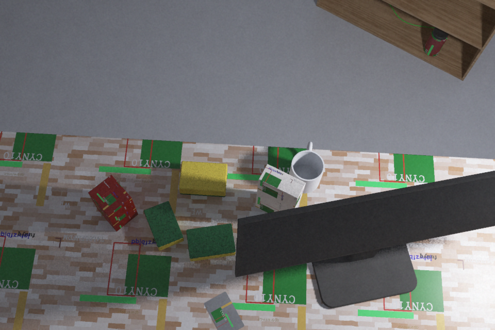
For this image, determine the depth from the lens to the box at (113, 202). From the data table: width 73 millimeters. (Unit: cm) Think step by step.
Physical span ≈ 7.3 cm (given)
Edge pixels: (100, 213), (126, 192)
Apparent span = √((126 − 100)² + (213 − 192)²) = 33 px
Focal length ≈ 640 px
Distance = focal length × physical span ÷ apparent span = 640 × 7.3 ÷ 33 = 141.6 cm
